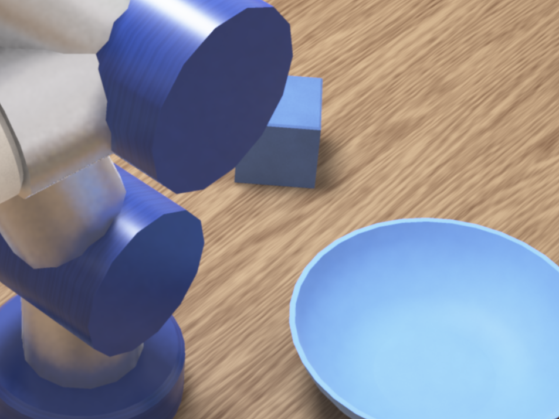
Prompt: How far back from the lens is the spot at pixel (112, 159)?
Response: 1.173 metres

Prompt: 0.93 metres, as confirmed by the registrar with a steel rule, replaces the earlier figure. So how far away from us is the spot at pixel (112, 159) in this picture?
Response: 0.93 metres

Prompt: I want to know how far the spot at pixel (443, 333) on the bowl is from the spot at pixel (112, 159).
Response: 0.191 metres

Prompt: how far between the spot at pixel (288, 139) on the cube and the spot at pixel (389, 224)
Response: 0.075 metres

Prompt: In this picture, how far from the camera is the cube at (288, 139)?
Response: 0.903 metres

